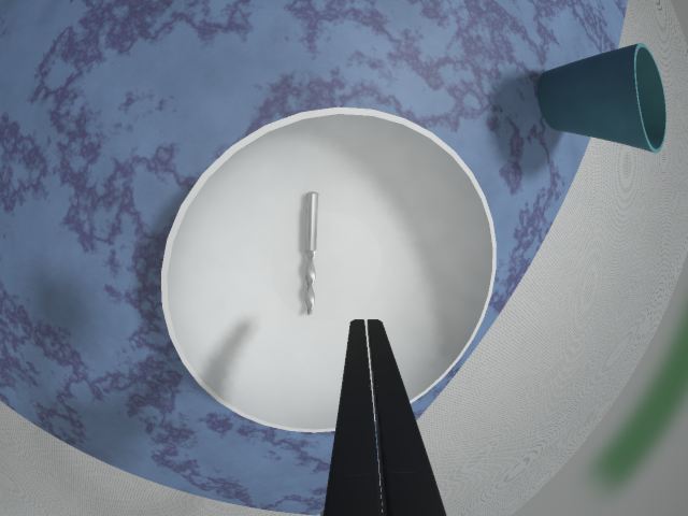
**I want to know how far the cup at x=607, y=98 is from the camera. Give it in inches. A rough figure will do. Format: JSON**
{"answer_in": 5}

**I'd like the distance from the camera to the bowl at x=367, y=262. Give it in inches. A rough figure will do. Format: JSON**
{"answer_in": 8}

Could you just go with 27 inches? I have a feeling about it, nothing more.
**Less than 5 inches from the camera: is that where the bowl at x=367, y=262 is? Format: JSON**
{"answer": false}

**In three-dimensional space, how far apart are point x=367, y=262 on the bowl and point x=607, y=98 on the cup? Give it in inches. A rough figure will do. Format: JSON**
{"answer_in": 8}

